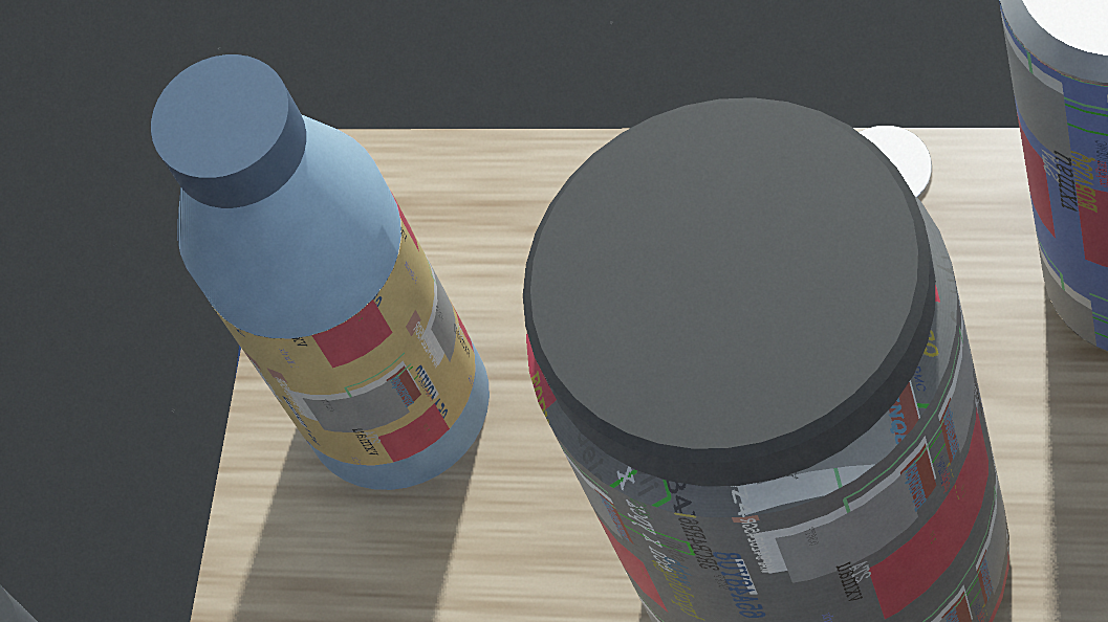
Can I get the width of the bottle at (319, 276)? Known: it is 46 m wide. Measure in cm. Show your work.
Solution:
46 m can't be right, so I'll go by the picture.
Distance from the camera: about 66.8 cm
Opposite edges: (228, 328), (401, 211)
Span in the image = sqrt((401 - 228)^2 + (328 - 211)^2) = 209 px
Focal length: about 2990 px
Real span = distance from the camera * span in the image / focal length = 66.8 * 209 / 2990 = 4.7 cm
